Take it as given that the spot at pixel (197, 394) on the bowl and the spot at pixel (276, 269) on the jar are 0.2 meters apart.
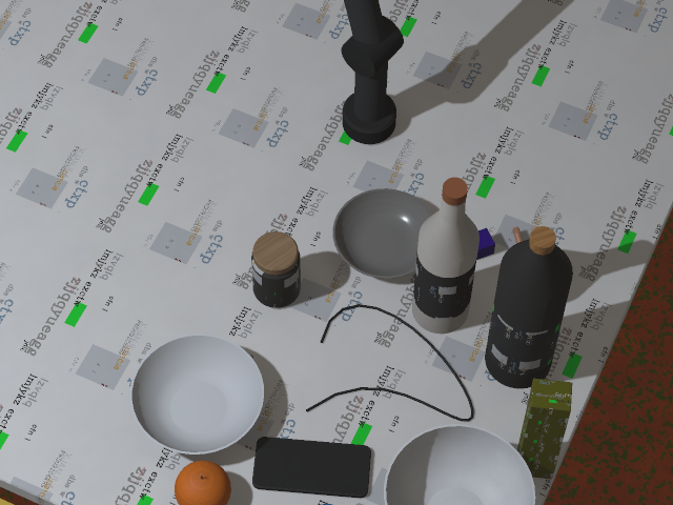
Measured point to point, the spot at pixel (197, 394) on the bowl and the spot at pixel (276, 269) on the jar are 0.2 meters apart.
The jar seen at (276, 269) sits 2.5 meters from the camera.
